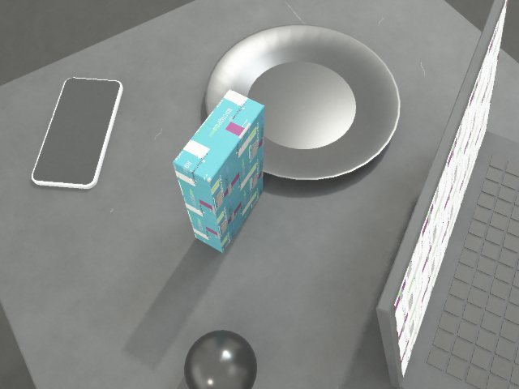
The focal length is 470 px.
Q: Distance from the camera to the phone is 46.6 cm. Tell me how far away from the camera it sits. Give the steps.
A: Depth ≈ 46.6 cm (from the question)
So the depth is 46.6 cm.
